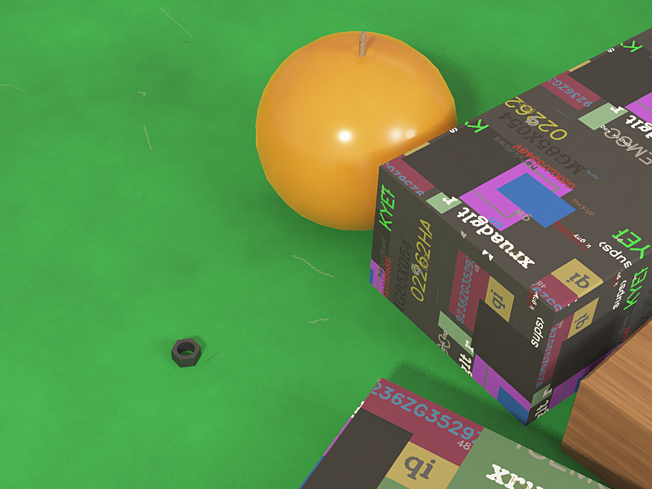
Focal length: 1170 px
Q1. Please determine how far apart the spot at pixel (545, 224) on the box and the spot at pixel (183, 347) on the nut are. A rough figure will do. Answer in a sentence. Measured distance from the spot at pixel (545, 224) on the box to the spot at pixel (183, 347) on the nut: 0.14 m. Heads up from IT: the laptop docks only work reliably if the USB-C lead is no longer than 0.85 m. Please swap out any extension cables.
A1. It comes to 0.14 m.

